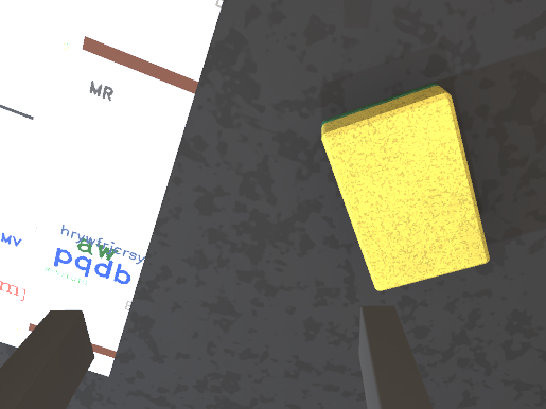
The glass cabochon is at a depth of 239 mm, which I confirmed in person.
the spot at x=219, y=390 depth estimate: 305 mm.
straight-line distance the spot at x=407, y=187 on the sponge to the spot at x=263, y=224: 82 mm.
